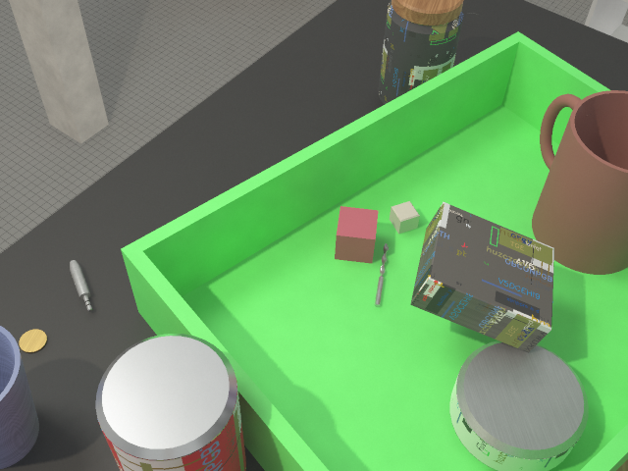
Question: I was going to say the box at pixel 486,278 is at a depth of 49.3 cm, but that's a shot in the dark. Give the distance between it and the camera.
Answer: ~48.7 cm

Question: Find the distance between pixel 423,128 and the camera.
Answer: ~64.1 cm

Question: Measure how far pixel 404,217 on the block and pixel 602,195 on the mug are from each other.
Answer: ~15 cm

